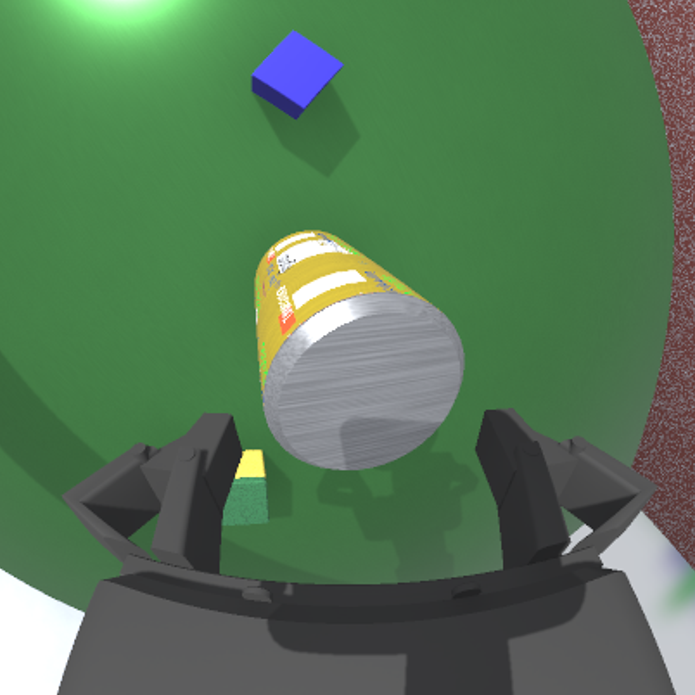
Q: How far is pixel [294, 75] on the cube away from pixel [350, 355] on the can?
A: 13.3 cm
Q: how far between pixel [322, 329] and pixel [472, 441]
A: 29.8 cm
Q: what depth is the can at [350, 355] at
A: 8.8 cm
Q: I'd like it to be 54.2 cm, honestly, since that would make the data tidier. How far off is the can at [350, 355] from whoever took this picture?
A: 8.8 cm
